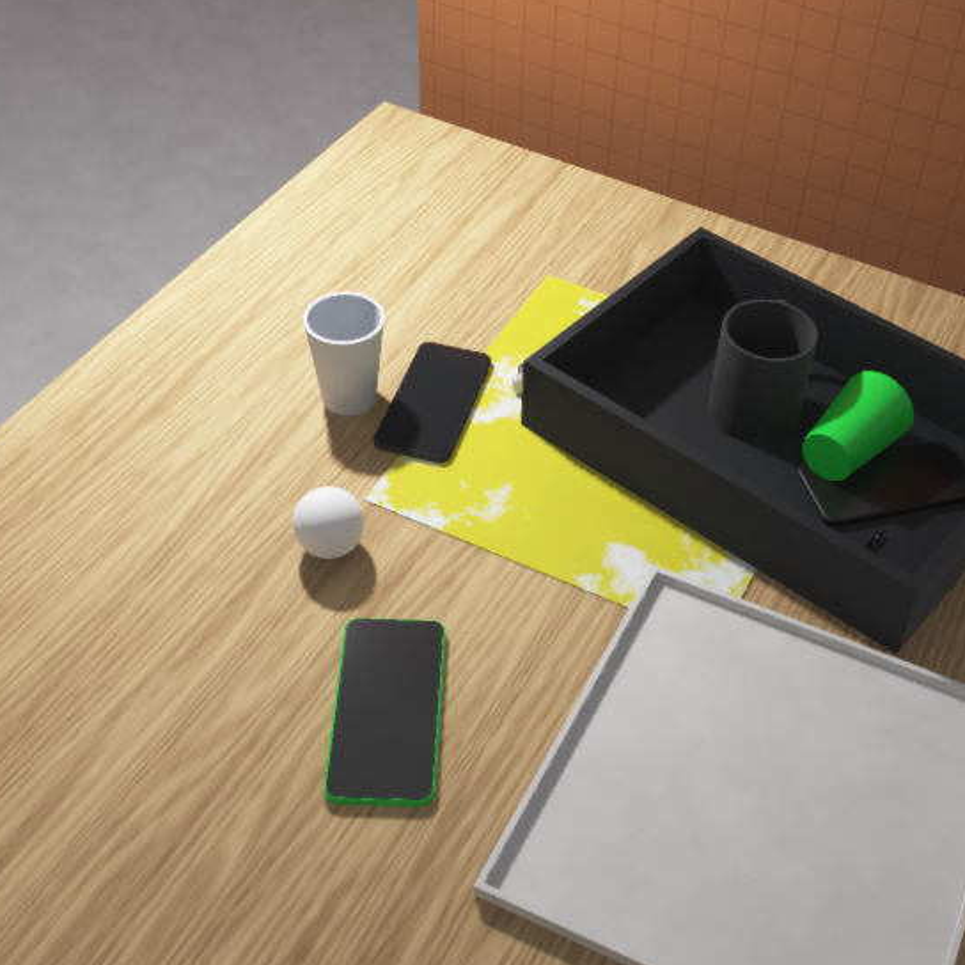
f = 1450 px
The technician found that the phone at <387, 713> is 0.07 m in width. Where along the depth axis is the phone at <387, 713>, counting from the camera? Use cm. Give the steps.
True span ≈ 7.0 cm (your figure)
Opposite edges: (334, 708), (438, 716)
Apparent span = √((438 − 334)² + (716 − 708)²) = 104 px
Distance = focal length × true span ÷ apparent span = 1450 × 7.0 ÷ 104 = 97.6 cm
